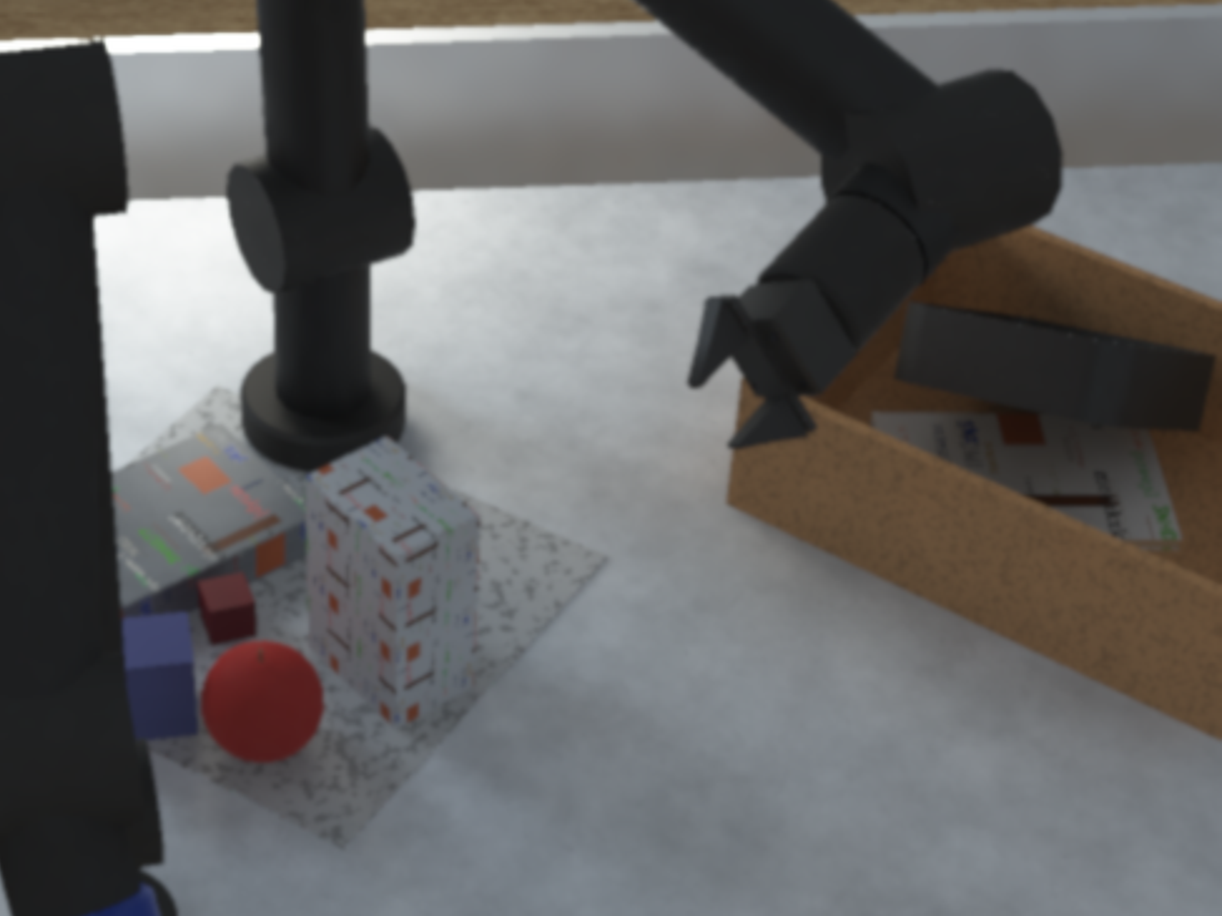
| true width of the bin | 0.06 meters |
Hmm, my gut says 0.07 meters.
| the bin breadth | 0.06 meters |
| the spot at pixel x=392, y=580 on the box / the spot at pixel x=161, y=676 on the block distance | 0.17 meters |
